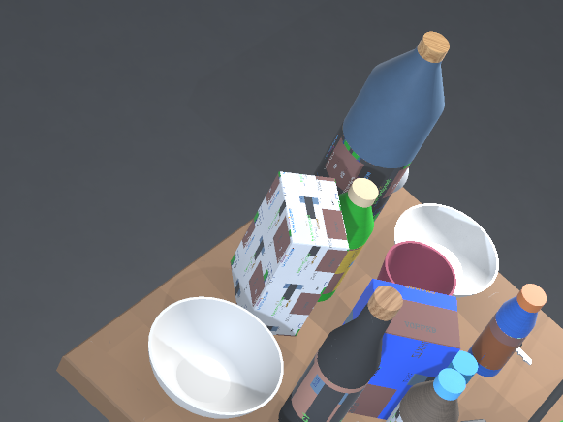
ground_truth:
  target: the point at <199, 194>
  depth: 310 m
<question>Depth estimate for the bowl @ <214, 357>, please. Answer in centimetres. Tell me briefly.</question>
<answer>Roughly 187 centimetres from the viewpoint.</answer>
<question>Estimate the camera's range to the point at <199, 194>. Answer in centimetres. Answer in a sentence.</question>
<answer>That 310 m doesn't fit this picture. I'd estimate 308 centimetres.</answer>
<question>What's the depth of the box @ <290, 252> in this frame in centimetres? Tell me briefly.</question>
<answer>Roughly 181 centimetres.</answer>
